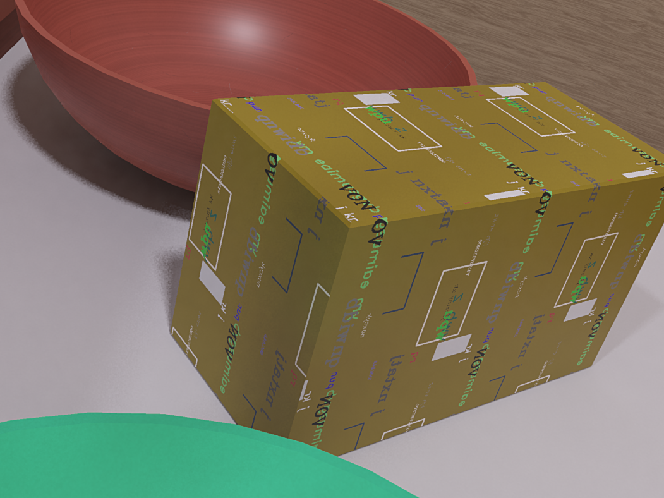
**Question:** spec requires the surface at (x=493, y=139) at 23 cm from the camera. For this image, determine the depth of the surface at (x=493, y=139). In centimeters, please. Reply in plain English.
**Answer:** That's 24.4 cm.

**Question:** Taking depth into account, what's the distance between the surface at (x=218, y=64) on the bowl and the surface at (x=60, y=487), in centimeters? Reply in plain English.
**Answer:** My estimate is 26.9 cm.

